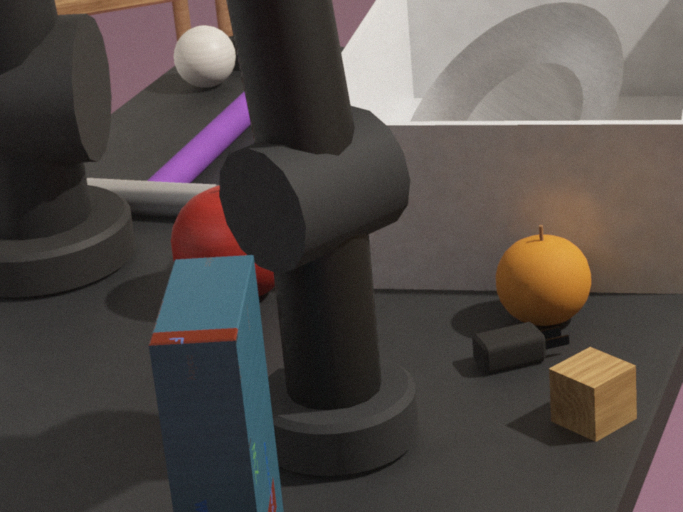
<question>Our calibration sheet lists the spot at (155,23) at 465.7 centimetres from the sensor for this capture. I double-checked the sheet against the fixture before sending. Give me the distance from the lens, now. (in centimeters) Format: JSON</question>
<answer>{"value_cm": 465.7}</answer>
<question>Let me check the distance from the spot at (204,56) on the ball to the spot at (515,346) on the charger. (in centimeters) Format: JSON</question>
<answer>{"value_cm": 70.1}</answer>
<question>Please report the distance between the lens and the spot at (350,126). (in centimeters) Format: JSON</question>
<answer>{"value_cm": 107.2}</answer>
